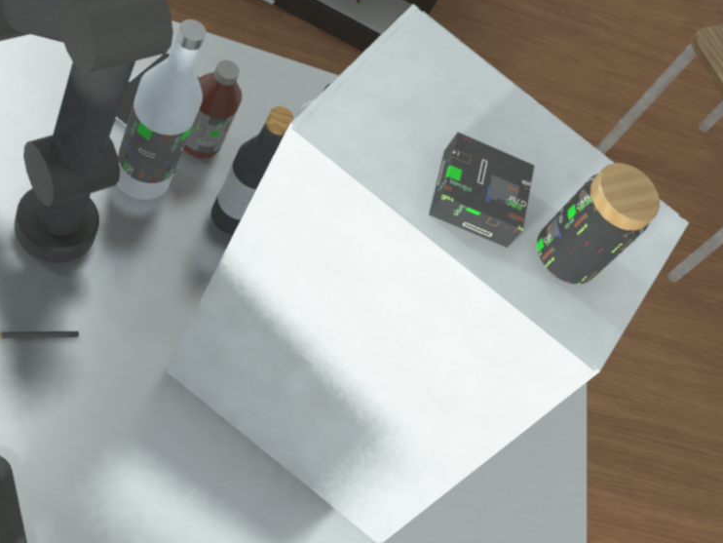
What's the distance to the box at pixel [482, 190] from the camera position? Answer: 99.1 centimetres
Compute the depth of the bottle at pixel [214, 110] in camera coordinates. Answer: 149 centimetres
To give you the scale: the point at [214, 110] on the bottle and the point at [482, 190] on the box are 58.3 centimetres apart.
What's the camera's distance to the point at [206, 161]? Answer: 154.9 centimetres
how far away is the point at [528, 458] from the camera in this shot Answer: 150.2 centimetres
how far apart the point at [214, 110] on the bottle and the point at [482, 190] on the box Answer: 58.3 centimetres
